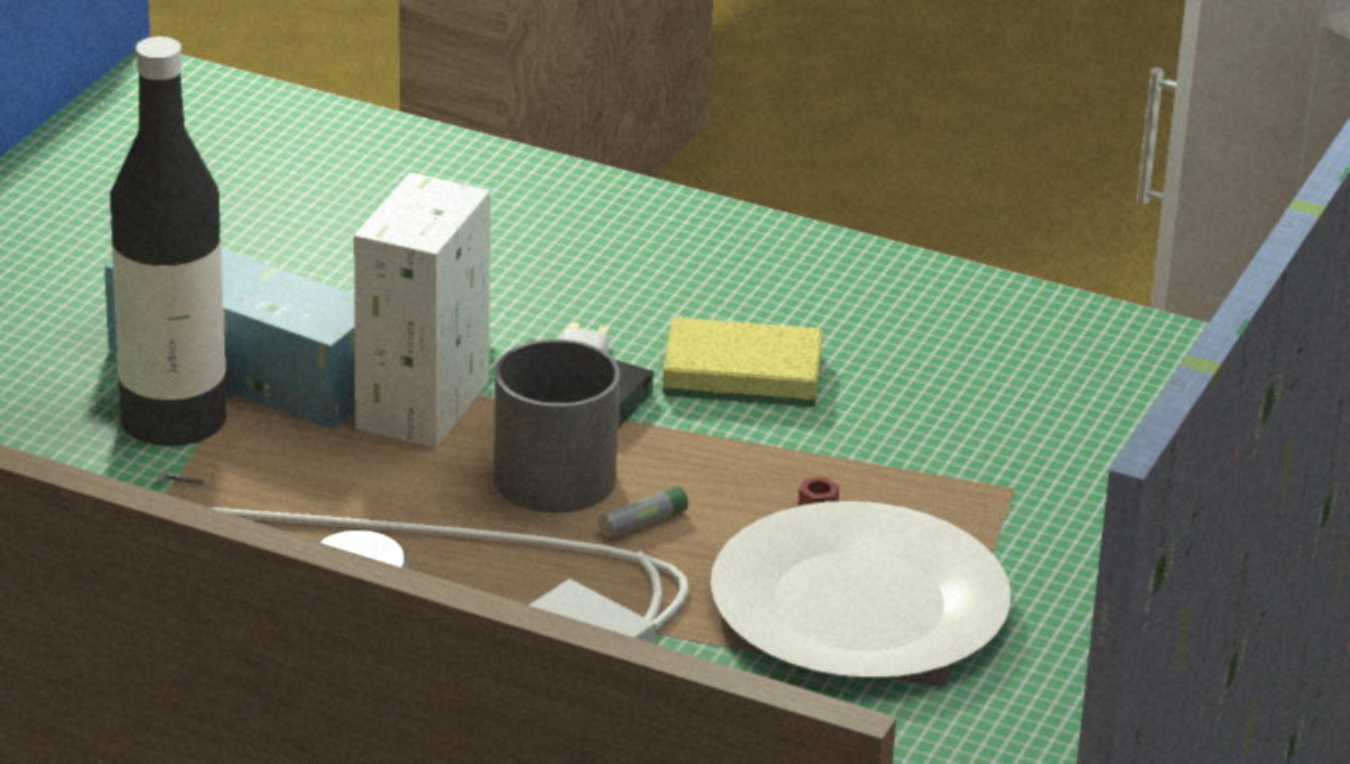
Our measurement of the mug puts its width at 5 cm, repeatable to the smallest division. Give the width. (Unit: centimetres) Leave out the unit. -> 5
